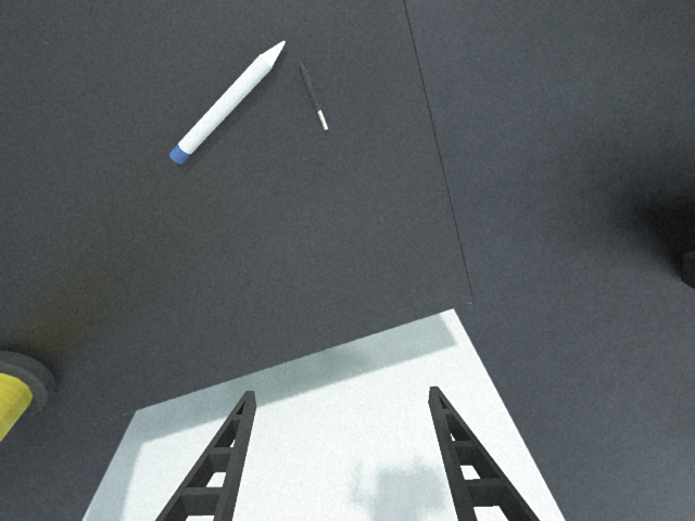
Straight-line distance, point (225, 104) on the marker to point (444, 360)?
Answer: Approximately 54.3 cm.
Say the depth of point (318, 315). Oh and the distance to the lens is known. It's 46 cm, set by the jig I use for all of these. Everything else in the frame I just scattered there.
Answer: 46 cm from the camera.
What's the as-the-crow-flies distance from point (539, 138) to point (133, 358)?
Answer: 104.5 cm
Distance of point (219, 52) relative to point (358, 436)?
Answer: It comes to 55.1 cm.
